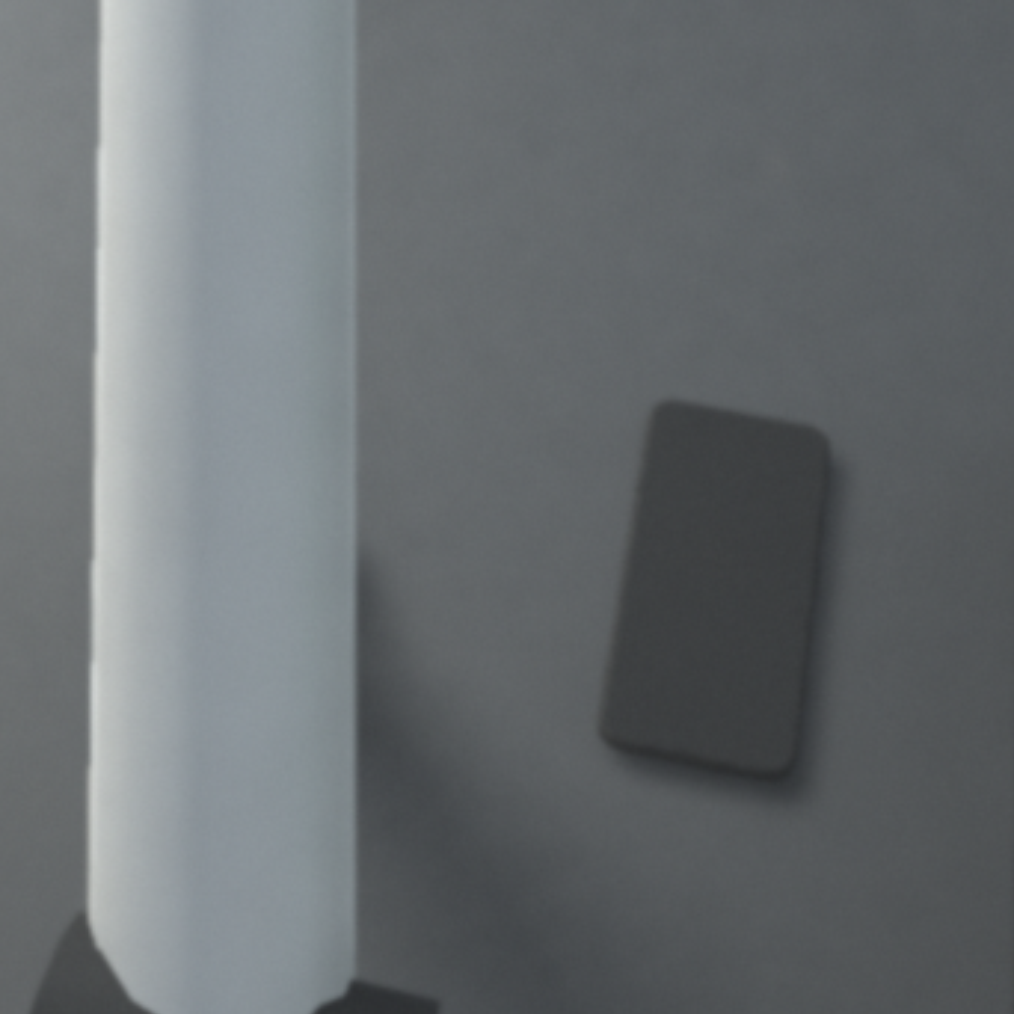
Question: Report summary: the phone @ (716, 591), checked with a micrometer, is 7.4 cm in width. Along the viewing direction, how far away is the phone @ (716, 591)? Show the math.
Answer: Real size ≈ 7.4 cm, as given
Edges: (620, 574), (810, 605)
Apparent size = √((810 - 620)² + (605 - 574)²) = 193 px
Focal length ≈ 2020 px
Depth = focal length · real size / apparent size = 2020 · 7.4 / 193 = 77.5 cm
